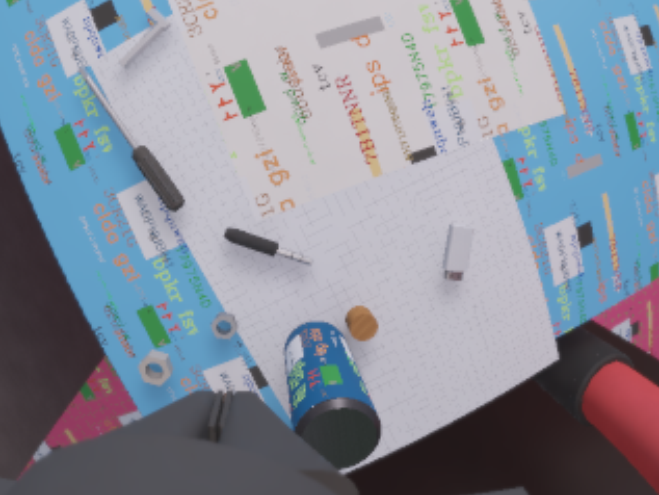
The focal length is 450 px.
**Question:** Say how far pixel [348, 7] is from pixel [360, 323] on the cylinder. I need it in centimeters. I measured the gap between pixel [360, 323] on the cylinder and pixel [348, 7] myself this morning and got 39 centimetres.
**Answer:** 39 centimetres, going by the figure you gave.

